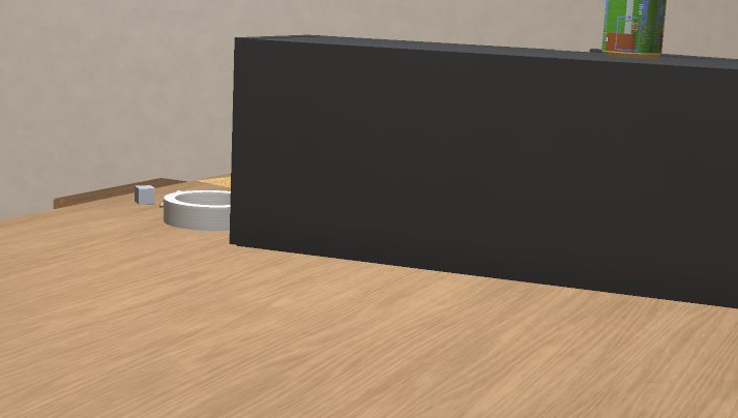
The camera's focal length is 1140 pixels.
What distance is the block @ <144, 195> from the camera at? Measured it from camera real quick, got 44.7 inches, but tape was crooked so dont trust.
49.2 inches.
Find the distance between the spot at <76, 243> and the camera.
41.2 inches.
